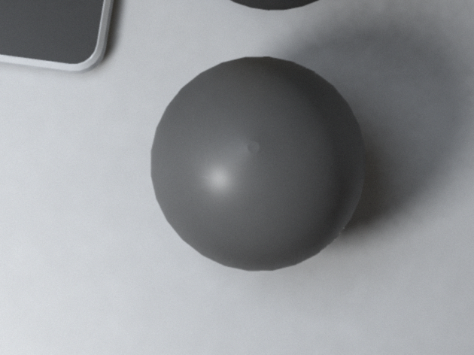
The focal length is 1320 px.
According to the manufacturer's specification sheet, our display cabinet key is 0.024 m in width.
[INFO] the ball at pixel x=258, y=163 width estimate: 0.064 m
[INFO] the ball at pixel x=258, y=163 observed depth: 0.377 m
